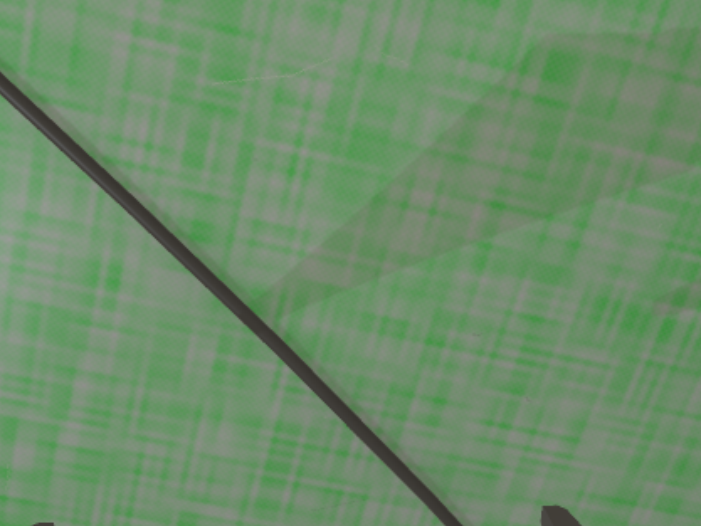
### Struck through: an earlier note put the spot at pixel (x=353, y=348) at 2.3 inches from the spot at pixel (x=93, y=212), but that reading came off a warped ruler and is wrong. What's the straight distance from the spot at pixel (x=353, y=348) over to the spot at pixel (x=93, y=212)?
2.7 inches

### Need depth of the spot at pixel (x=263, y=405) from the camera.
7.7 inches

